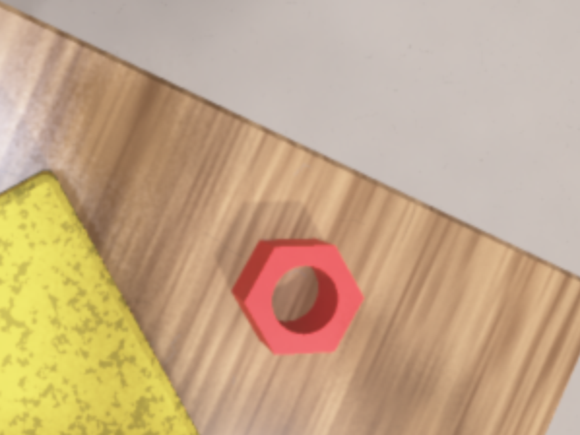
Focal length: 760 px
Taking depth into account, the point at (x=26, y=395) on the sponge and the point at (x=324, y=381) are 10.1 cm apart.
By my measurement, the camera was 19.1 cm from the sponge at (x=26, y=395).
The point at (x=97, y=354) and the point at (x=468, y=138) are 112.3 cm apart.
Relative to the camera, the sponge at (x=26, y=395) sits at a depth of 19.1 cm.
